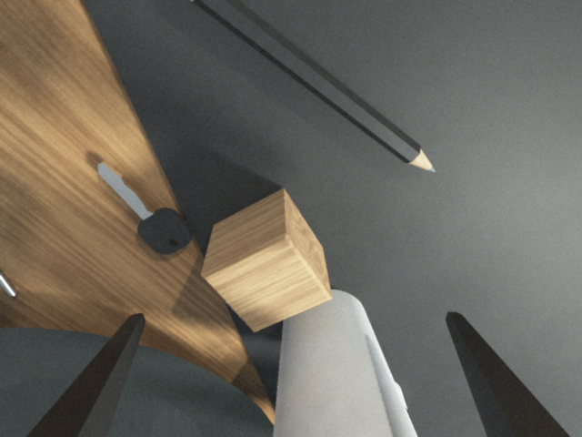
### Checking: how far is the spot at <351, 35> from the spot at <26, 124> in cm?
12.9 cm

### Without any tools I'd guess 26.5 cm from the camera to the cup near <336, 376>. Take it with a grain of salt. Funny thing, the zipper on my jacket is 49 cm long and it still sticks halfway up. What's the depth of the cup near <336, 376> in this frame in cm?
14.3 cm

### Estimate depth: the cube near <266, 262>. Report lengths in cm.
13.3 cm

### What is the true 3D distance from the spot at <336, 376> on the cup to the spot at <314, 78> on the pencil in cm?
11.2 cm

